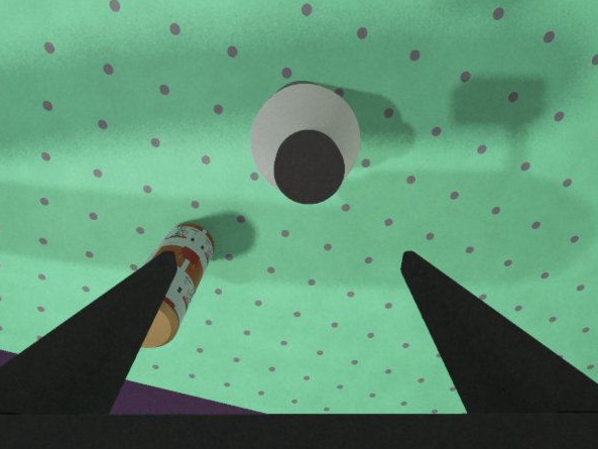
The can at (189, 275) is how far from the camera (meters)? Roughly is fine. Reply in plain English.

It's roughly 0.28 m from the lens.

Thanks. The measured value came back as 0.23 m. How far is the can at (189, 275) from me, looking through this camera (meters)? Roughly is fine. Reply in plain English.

I'll go with the given 0.23 m.

